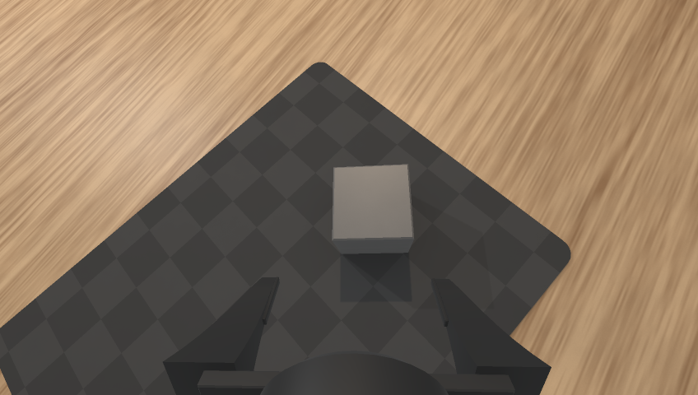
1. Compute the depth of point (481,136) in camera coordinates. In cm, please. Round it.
Its depth is about 31 cm.
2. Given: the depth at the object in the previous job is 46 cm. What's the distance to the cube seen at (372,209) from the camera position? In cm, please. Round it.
Maybe 23 cm.
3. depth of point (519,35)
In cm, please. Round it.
The camera is 35 cm from point (519,35).
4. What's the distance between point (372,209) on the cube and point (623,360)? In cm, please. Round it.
About 22 cm.
